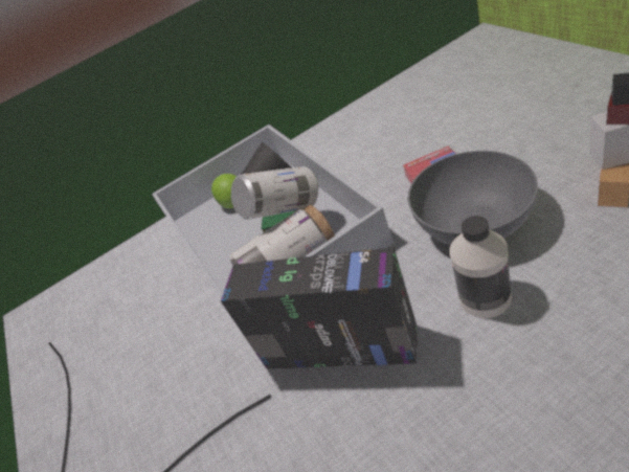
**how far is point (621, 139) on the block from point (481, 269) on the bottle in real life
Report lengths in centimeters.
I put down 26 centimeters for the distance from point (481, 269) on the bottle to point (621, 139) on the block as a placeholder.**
About 27.7 centimeters.

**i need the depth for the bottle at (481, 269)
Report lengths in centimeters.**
About 58.6 centimeters.

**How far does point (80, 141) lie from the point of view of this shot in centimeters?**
About 330.3 centimeters.

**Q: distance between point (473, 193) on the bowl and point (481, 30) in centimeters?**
About 58 centimeters.

